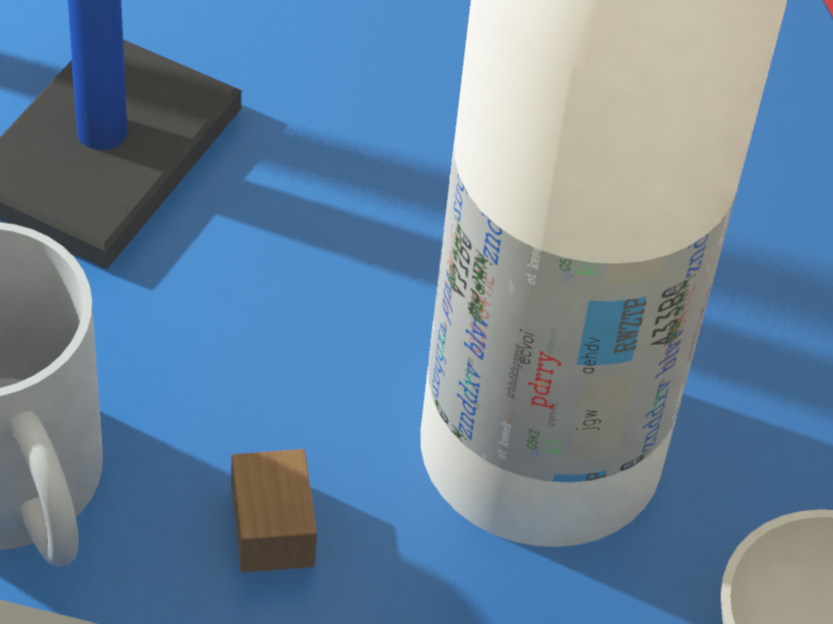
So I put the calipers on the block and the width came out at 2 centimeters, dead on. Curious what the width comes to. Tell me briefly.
2 centimeters
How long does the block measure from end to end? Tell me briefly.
3 centimeters.
